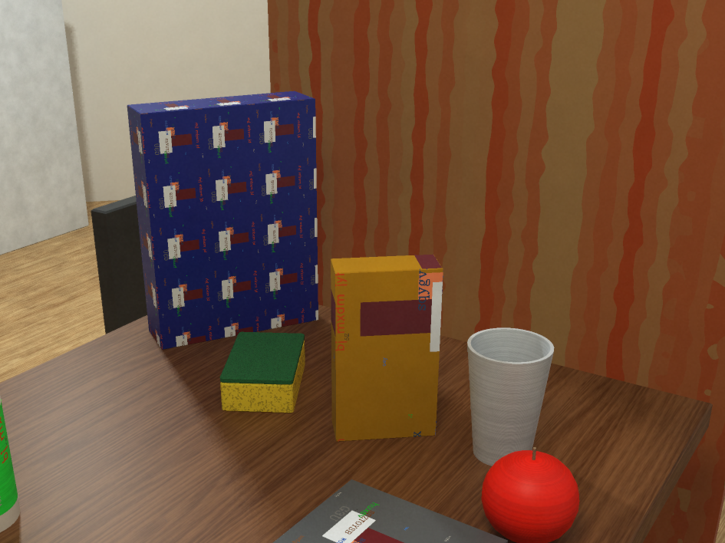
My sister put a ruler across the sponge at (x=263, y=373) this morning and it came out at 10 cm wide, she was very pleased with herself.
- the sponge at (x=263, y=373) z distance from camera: 111 cm
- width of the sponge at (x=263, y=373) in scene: 10 cm
